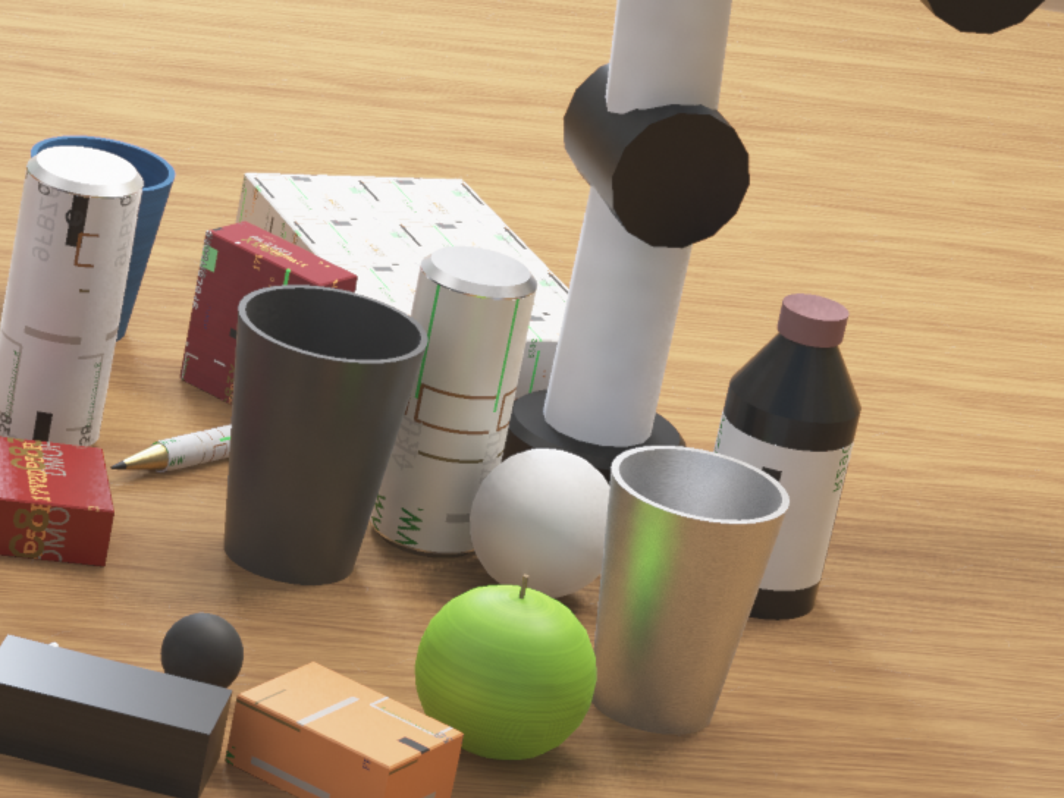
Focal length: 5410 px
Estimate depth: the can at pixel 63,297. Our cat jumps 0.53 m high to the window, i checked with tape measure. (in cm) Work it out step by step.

Real size ≈ 13.4 cm
Edge pixels: (41, 440), (89, 149)
Size in pixels = √((89 - 41)² + (440 - 149)²) = 295 px
Distance = focal length × real size / size in pixels = 5410 × 13.4 / 295 = 245.7 cm
